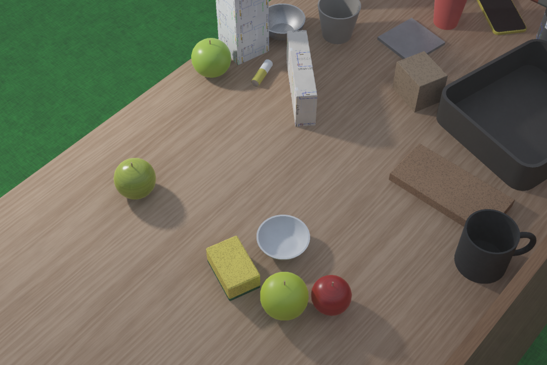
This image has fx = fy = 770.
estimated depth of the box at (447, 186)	136 centimetres
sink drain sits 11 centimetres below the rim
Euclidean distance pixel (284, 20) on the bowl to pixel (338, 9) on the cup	12 centimetres
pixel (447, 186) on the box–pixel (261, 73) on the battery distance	44 centimetres
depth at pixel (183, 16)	309 centimetres
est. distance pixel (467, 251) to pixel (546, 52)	53 centimetres
